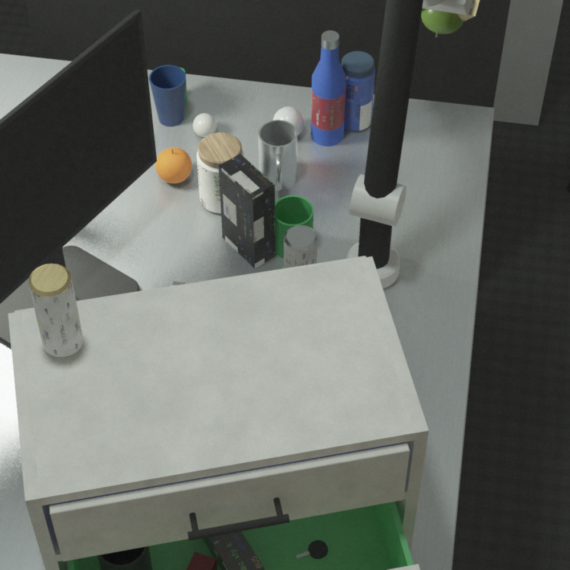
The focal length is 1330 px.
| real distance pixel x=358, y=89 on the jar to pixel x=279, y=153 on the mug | 0.2 m |
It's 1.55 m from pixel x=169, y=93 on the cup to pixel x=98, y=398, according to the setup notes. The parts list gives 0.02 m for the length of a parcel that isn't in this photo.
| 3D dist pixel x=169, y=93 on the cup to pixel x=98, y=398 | 1.55 m |
